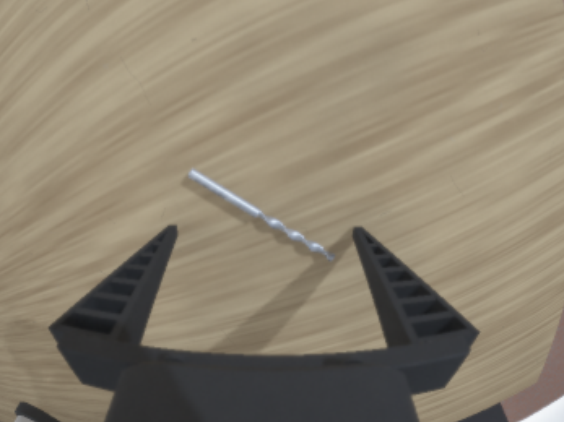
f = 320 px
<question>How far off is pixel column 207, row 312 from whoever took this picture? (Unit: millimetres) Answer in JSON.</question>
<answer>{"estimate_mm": 145}</answer>
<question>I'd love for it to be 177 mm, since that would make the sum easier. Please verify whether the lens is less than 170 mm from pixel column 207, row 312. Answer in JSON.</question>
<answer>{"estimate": true}</answer>
